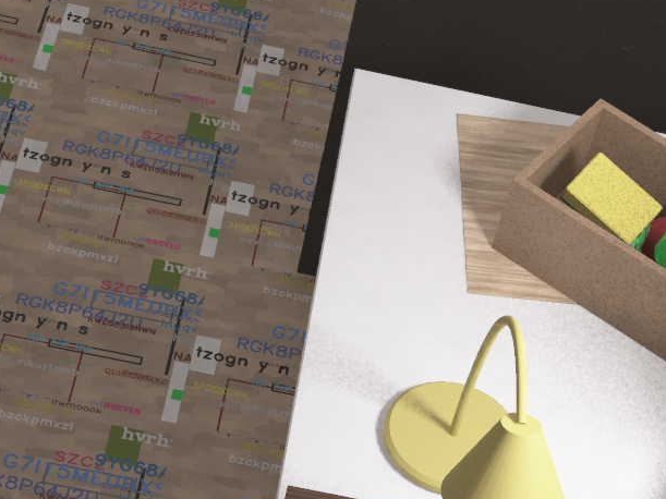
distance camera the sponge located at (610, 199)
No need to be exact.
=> About 2.7 m
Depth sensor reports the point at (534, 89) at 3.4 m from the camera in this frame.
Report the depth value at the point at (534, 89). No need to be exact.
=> 3.4 m
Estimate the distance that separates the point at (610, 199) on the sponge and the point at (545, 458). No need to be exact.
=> About 0.6 m
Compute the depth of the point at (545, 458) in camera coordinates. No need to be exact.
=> About 2.2 m
